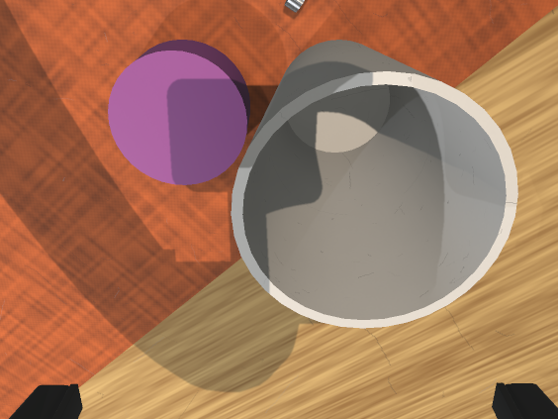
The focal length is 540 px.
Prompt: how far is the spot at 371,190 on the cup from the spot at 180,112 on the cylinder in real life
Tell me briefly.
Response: 0.083 m or so.

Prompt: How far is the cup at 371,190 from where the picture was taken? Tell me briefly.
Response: Maybe 0.213 m.

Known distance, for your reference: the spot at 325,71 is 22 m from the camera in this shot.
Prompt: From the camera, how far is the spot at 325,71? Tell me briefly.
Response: About 0.143 m, going by the photo. Is 22 m a typo?

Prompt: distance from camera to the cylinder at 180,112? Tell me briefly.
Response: Roughly 0.218 m from the viewpoint.

